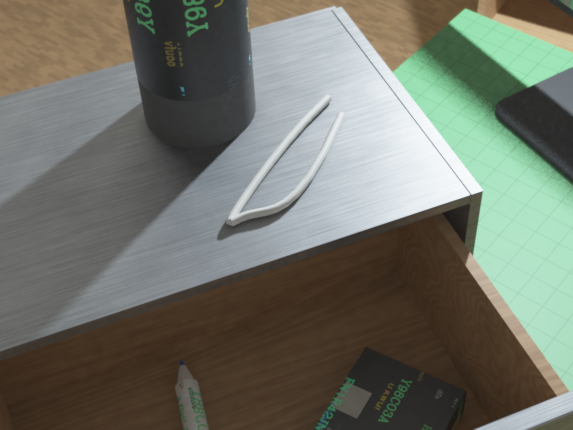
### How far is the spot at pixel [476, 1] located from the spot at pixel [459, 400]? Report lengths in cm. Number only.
205.5

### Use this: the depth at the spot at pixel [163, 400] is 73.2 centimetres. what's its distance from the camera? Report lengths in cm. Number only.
73.2

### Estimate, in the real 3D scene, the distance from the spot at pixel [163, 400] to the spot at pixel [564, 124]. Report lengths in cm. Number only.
83.2

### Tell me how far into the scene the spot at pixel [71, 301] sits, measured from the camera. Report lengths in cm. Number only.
60.9

